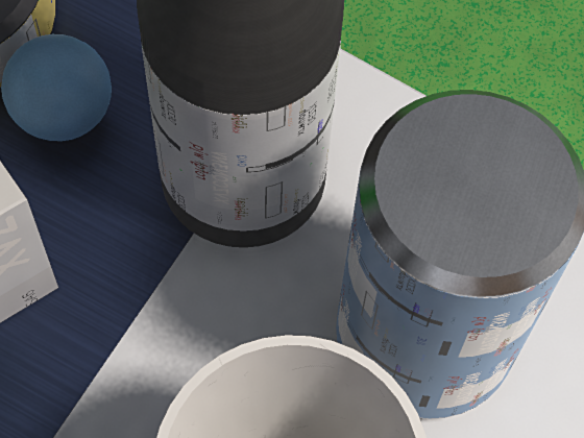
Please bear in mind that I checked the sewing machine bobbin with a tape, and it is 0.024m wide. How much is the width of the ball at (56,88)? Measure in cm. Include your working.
Distance ~ 46.6 cm
Opposite edges: (1, 87), (111, 87)
Apparent size = 111 - 1 = 110 px
Focal length ~ 1270 px
Actual size = distance * apparent size / focal length = 46.6 * 110 / 1270 = 4.0 cm
